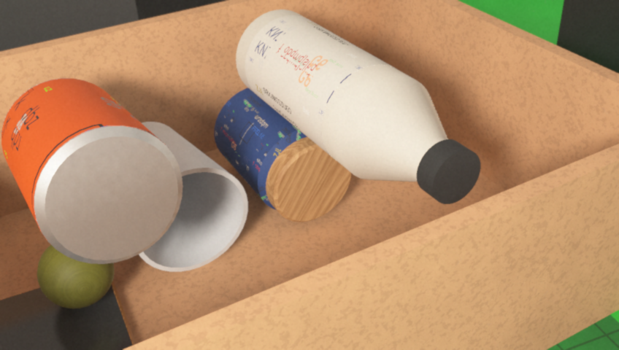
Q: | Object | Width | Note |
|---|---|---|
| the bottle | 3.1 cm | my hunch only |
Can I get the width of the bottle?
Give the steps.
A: Depth ≈ 38.5 cm
Edge pixels: (331, 156), (385, 62)
Size in pixels = √((385 - 331)² + (156 - 62)²) = 108 px
Focal length ≈ 690 px
Physical size = depth × size in pixels / focal length = 38.5 × 108 / 690 = 6.0 cm
